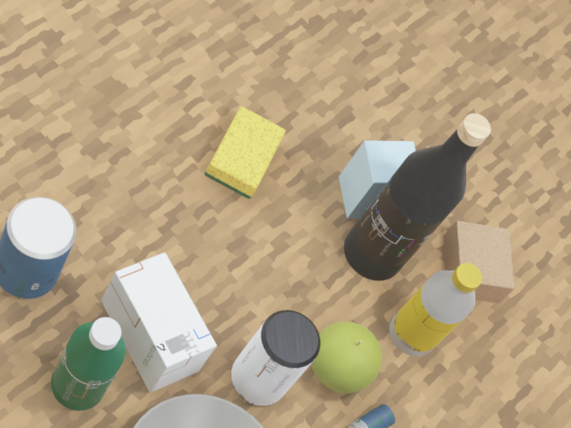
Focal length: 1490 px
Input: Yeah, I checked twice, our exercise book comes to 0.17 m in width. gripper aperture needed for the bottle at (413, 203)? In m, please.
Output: I'd estimate 0.07 m.
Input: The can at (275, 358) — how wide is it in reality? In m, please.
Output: roughly 0.06 m
